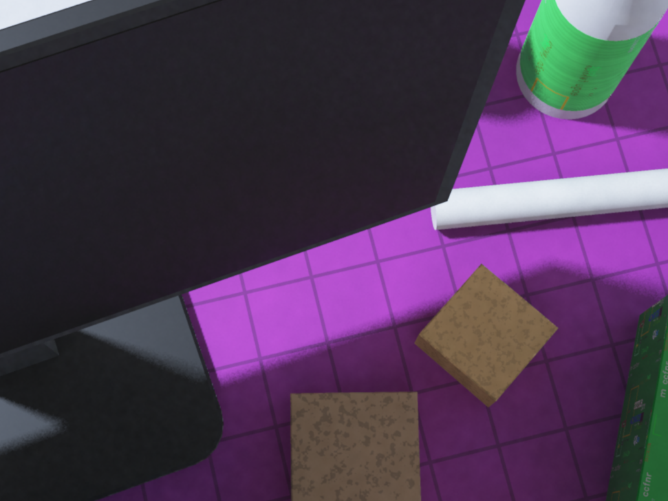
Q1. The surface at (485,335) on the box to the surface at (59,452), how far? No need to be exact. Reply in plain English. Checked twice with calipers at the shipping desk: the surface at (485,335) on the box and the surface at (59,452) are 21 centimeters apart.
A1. I'll go with the given 21 centimeters.

